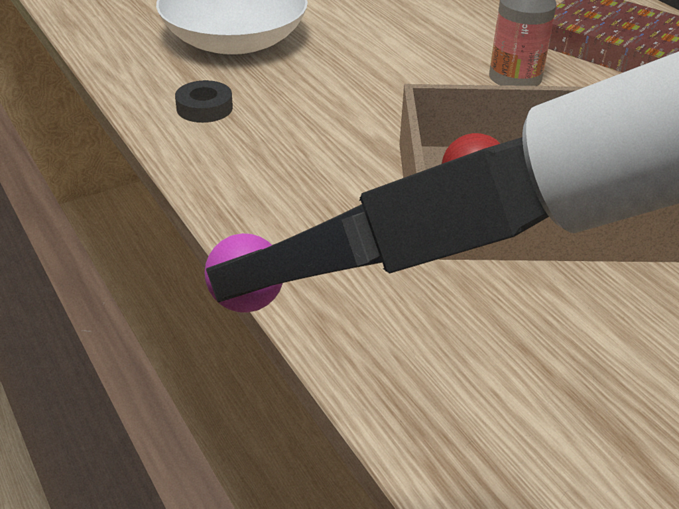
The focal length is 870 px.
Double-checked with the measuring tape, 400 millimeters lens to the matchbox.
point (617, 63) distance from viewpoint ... 1109 millimeters
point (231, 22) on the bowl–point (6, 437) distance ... 829 millimeters
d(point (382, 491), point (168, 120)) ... 546 millimeters
